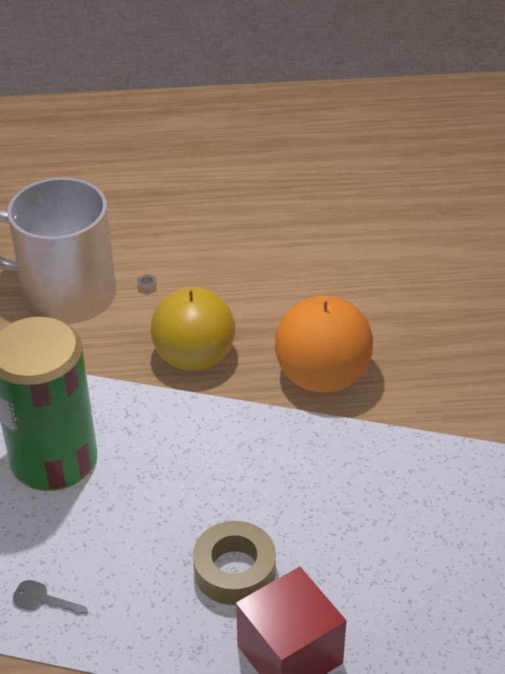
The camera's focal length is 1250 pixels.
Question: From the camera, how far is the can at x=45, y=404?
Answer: Roughly 85.9 centimeters

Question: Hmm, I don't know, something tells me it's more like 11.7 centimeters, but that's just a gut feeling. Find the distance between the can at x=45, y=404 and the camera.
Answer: Roughly 85.9 centimeters

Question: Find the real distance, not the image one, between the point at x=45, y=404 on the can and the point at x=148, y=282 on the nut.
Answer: Roughly 25.7 centimeters

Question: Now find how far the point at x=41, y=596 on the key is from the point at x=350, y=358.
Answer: Roughly 29 centimeters

